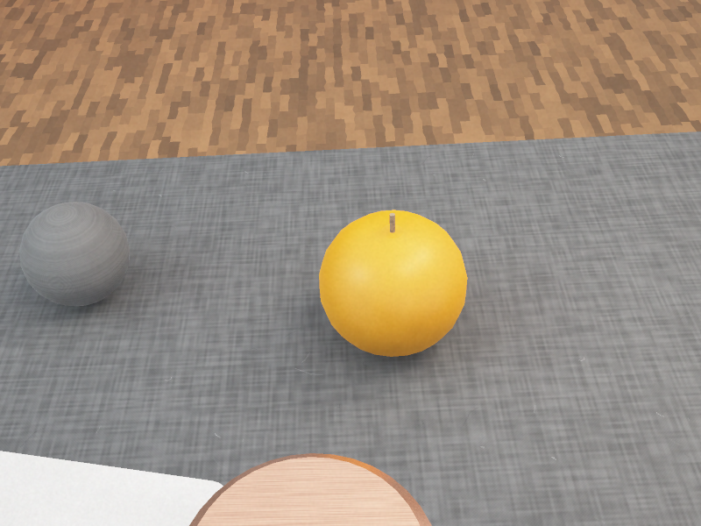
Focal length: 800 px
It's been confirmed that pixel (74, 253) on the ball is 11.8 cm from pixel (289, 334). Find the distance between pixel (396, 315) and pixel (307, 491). 14.7 cm
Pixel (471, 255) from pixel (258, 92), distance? 198.2 cm
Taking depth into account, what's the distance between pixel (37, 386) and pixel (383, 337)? It comes to 18 cm.
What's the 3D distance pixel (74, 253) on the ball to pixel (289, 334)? 11.8 cm, as you mentioned.
